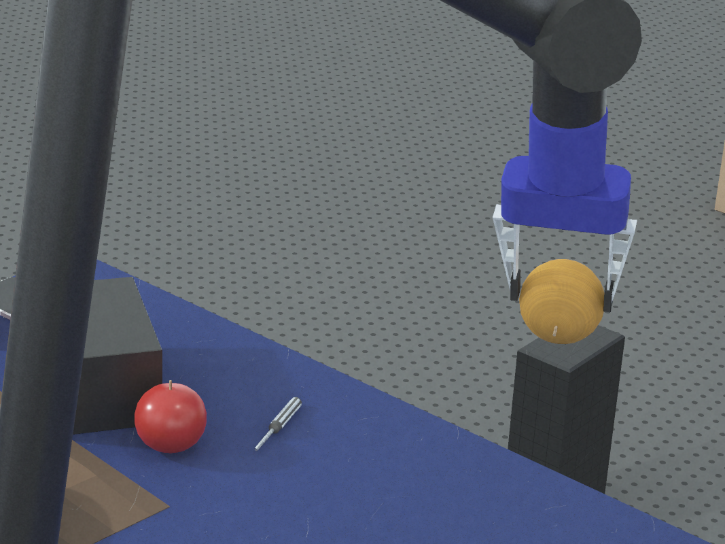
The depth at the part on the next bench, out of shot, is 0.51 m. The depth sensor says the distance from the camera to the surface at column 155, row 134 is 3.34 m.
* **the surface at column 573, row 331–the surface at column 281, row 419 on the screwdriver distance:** 0.39 m.
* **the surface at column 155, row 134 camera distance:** 3.34 m.
